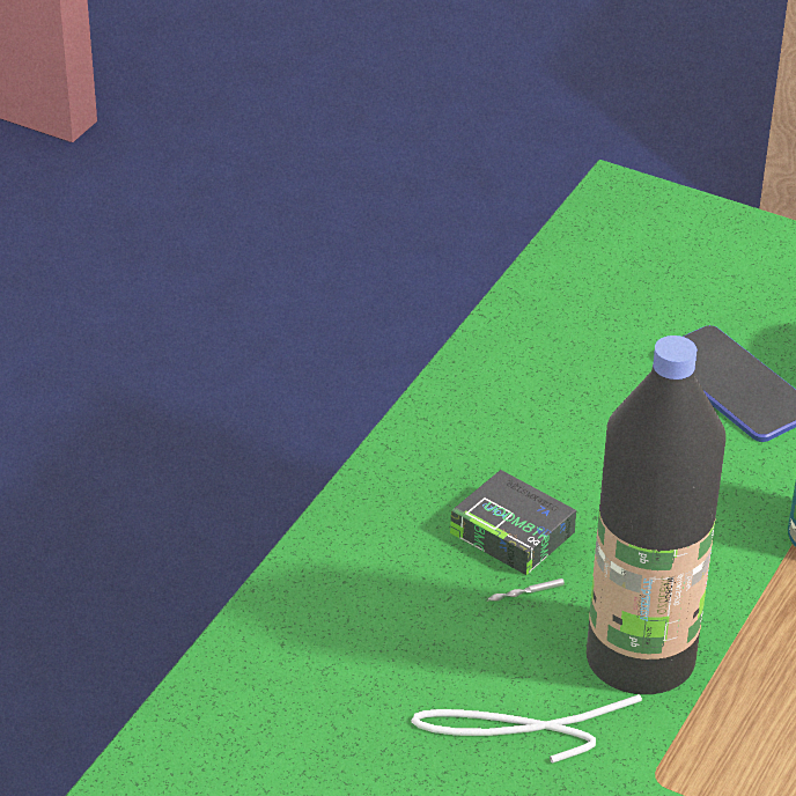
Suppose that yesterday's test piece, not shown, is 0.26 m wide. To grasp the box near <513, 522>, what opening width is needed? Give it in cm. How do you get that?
Depth ≈ 203.5 cm
Edges: (468, 496), (557, 546)
Size in the image = √((557 − 468)² + (546 − 496)²) = 102 px
Focal length ≈ 2460 px
True size = depth × size in the image ÷ focal length = 203.5 × 102 ÷ 2460 = 8.4 cm
